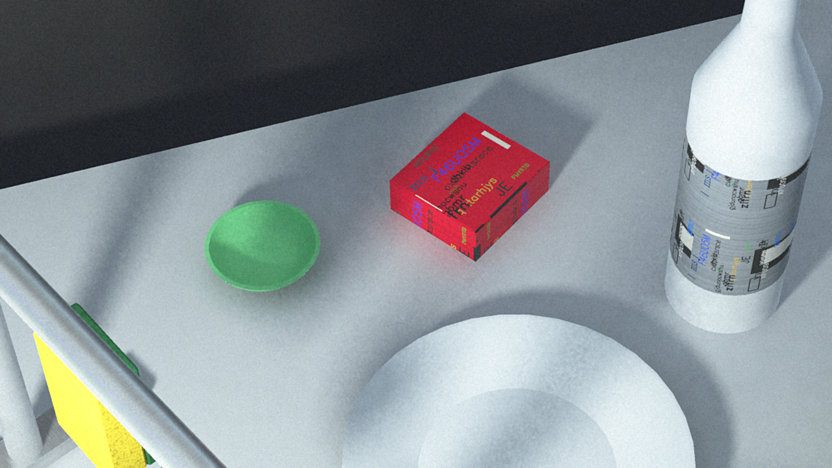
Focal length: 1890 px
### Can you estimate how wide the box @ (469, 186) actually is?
0.09 metres wide.

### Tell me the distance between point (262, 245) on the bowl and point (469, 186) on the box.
It comes to 0.15 metres.

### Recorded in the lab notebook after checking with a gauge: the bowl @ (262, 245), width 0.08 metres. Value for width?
No need to estimate: it's 0.08 metres.

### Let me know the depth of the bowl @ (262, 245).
1.33 metres.

